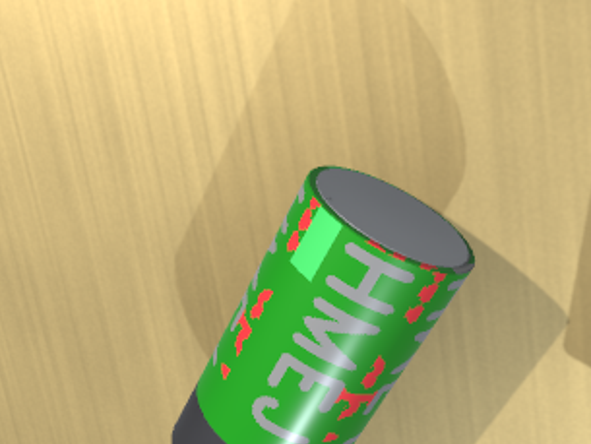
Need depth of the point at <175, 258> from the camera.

approx. 15 cm

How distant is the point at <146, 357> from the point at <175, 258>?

approx. 2.1 cm

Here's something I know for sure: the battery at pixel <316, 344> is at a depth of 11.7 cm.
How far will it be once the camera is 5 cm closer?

6.7 cm

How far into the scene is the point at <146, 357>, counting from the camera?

approx. 15.7 cm

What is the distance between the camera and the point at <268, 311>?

approx. 12 cm

